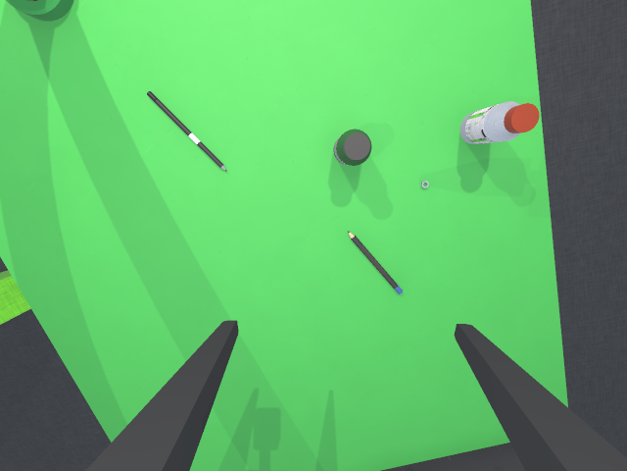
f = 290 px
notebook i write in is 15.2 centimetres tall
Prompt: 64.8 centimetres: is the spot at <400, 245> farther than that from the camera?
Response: no

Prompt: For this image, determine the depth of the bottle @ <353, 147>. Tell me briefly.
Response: 33.4 centimetres, roughly.

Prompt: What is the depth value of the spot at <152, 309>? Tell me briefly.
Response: 48.6 centimetres.

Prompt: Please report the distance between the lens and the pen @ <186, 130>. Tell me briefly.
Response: Approximately 40.7 centimetres.

